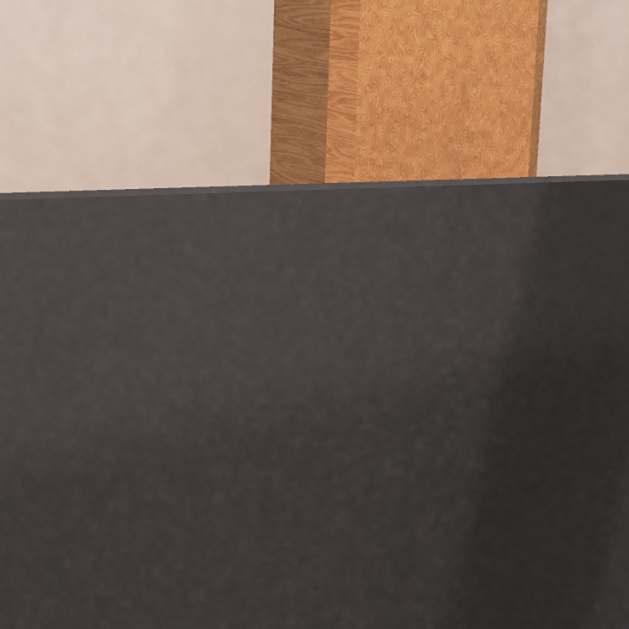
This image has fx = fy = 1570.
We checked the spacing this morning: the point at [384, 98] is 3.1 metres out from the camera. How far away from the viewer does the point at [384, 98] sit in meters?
3.1 metres
